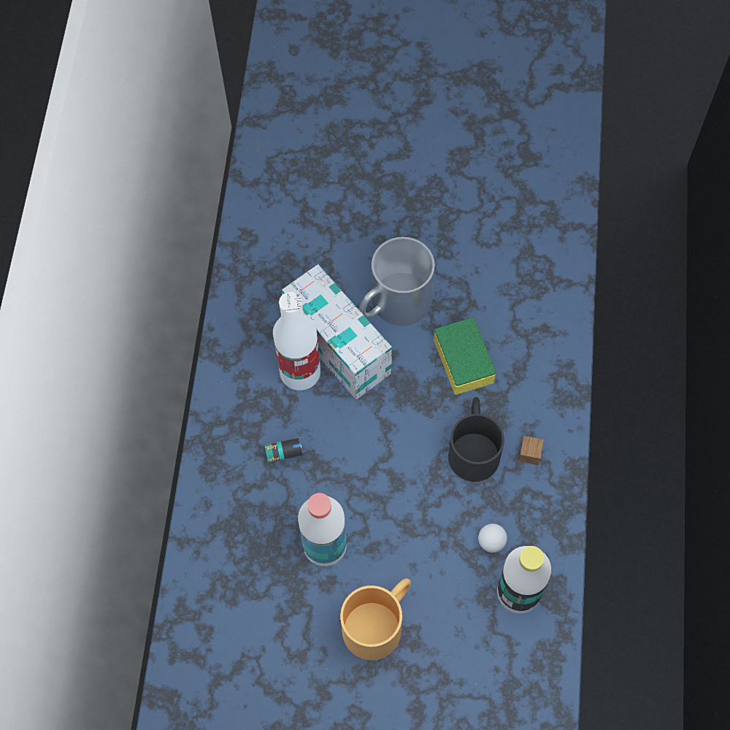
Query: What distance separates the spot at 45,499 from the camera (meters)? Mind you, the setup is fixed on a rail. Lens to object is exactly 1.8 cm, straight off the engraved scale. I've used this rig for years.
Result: 1.8 cm can't be right. It looks like about 1.81 meters.
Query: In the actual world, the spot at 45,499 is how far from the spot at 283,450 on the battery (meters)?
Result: Approximately 0.34 meters
